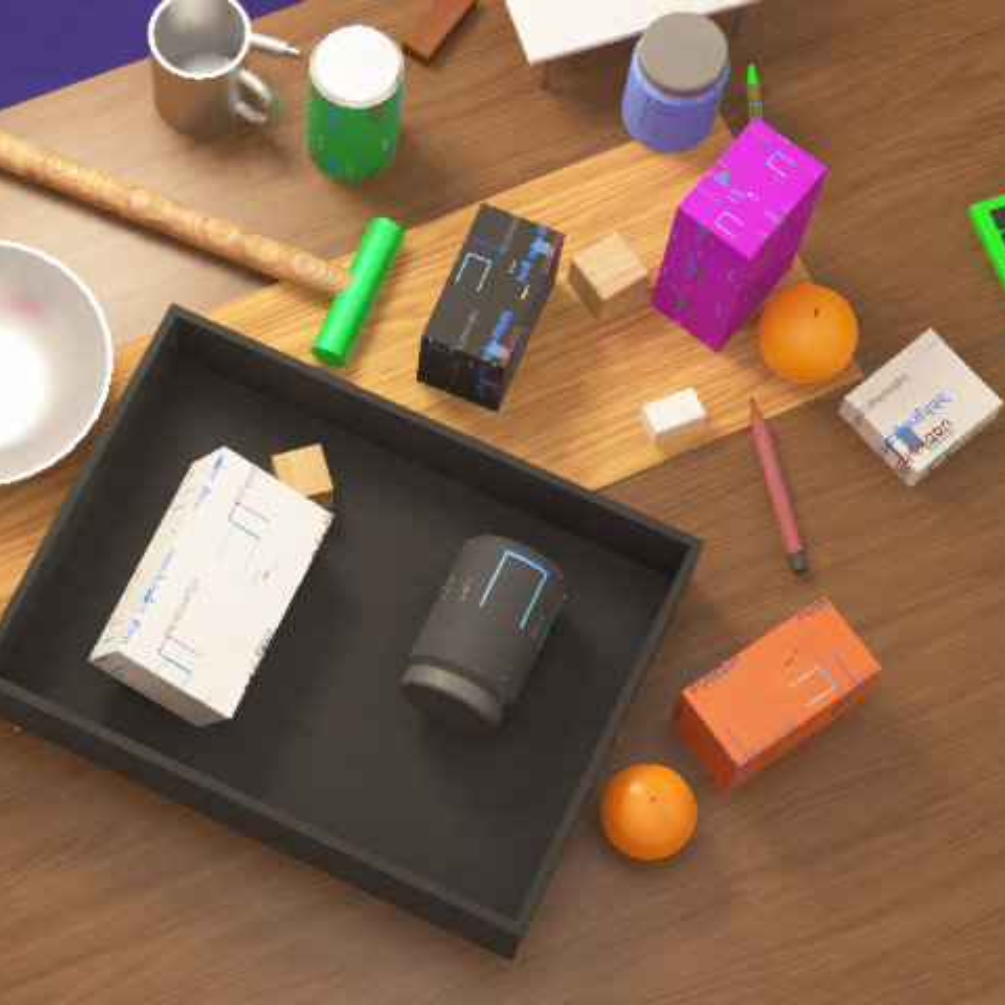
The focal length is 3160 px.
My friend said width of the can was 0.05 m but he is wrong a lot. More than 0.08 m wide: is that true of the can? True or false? False
